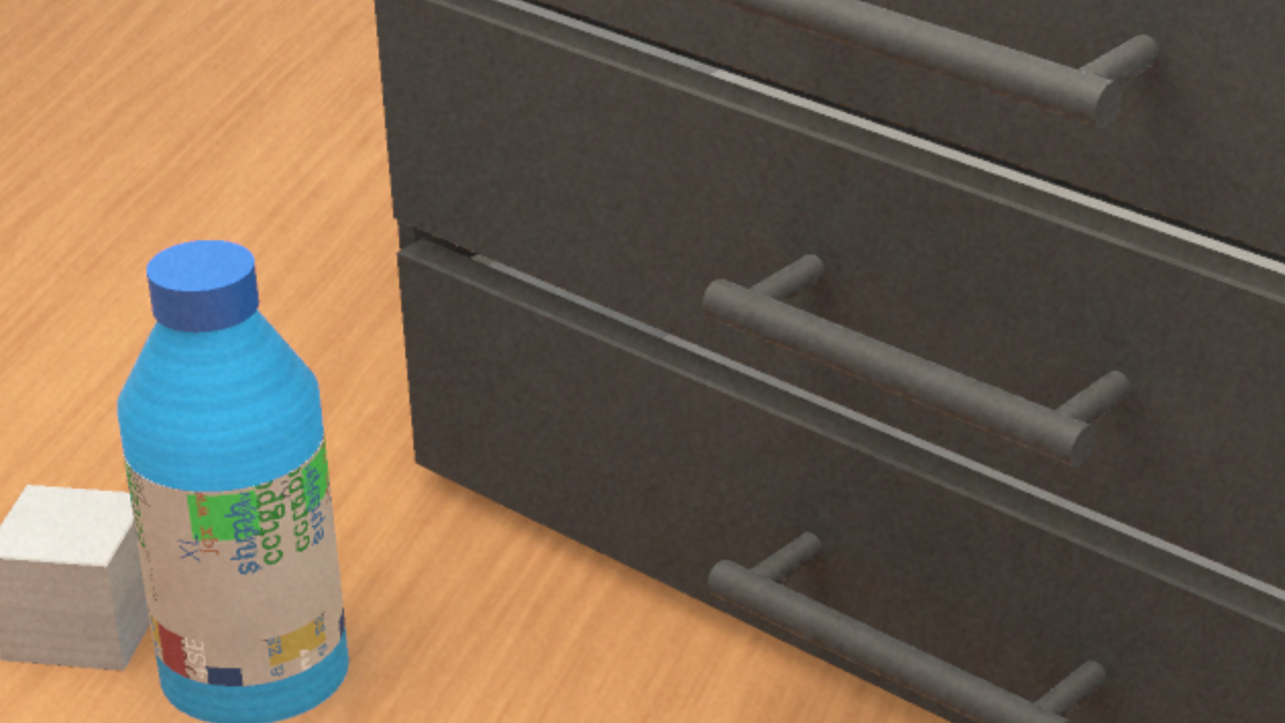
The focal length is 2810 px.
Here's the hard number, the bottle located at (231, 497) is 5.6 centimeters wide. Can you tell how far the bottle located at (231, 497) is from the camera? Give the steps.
Real size ≈ 5.6 cm (given)
Endpoints: (132, 497), (327, 467)
Apparent size = √((327 − 132)² + (497 − 467)²) = 197 px
Depth = focal length × real size ÷ apparent size = 2810 × 5.6 ÷ 197 = 79.9 cm
